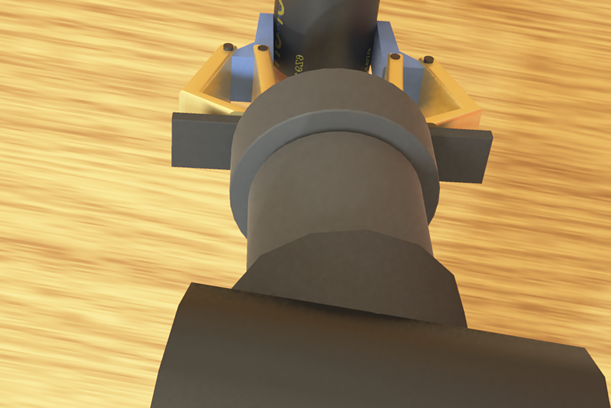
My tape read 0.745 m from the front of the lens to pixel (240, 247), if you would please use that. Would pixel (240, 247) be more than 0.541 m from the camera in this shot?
yes
